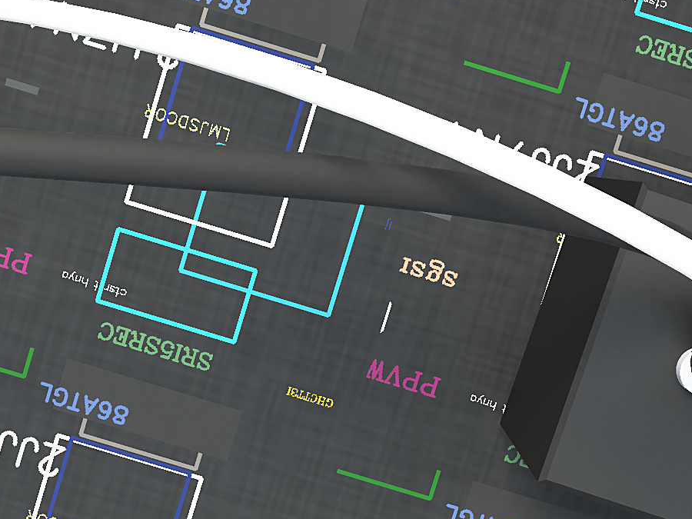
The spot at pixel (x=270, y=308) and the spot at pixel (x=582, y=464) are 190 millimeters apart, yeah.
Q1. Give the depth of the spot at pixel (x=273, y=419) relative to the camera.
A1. 693 millimeters

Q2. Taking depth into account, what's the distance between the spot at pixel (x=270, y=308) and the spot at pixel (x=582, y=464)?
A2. 190 millimeters

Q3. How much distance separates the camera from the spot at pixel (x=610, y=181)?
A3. 623 millimeters

